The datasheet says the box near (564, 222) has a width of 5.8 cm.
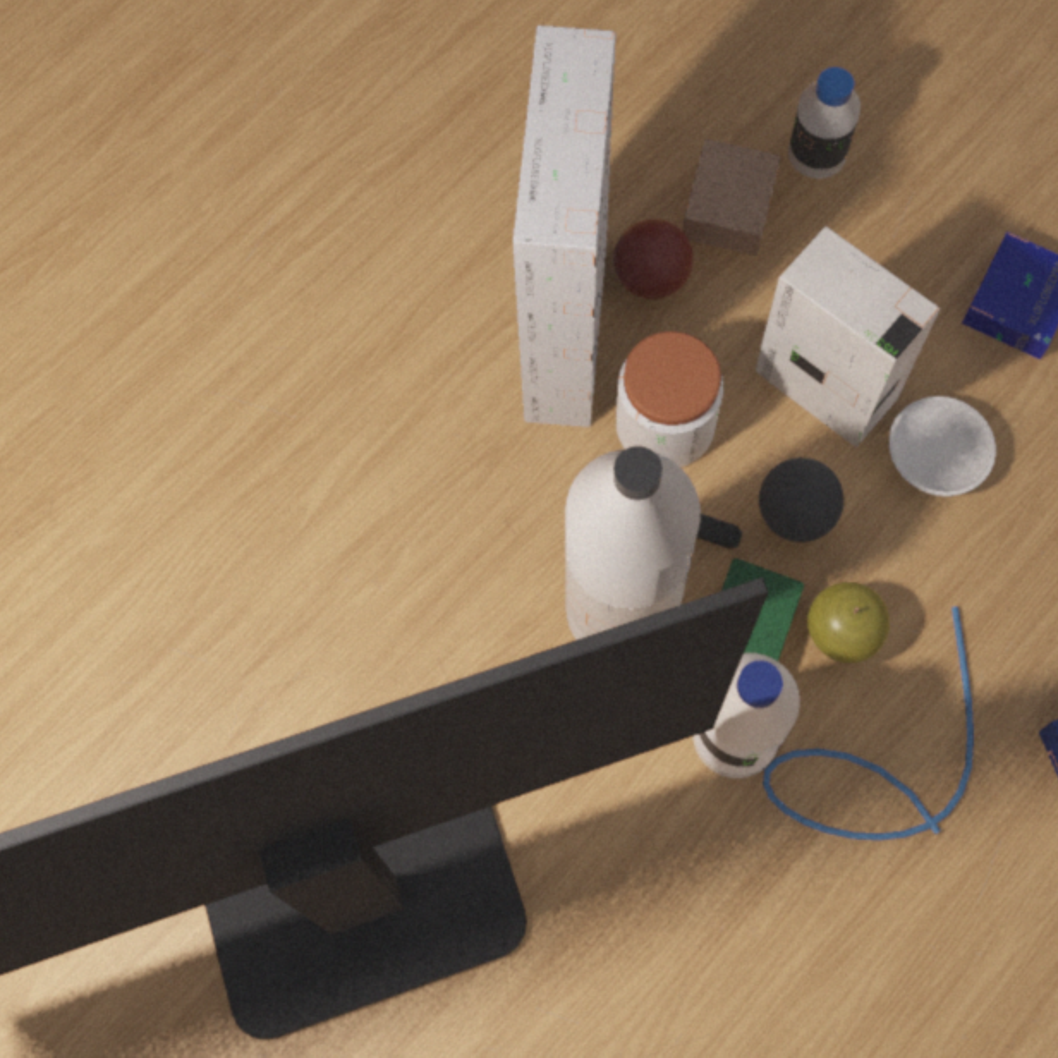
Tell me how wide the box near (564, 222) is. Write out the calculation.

True span = 5.8 cm (from the question)
There's nothing to calculate: the width is 5.8 cm.
